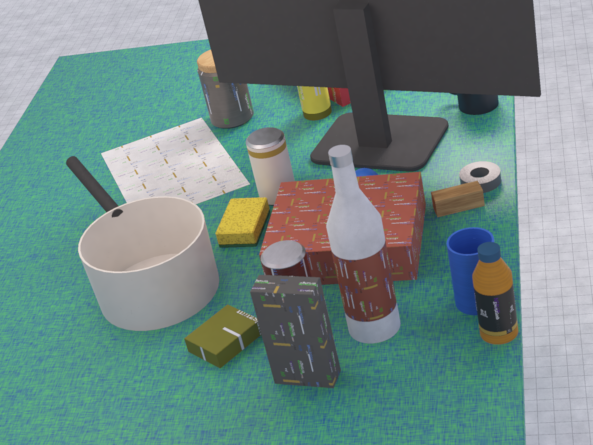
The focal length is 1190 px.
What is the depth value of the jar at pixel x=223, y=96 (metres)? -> It's 2.25 m away.
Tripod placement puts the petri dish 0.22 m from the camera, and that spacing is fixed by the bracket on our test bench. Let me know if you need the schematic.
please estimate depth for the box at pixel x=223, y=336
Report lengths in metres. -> Maybe 1.73 m.
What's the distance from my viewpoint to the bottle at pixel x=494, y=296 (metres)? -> 1.59 m or so.
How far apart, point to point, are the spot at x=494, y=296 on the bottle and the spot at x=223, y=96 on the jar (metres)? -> Close to 0.84 m.
